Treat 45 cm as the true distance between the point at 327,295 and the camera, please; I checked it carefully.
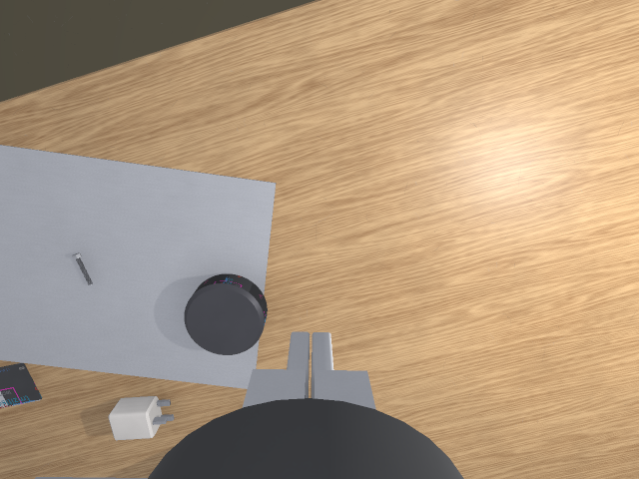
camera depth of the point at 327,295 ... 45 cm.
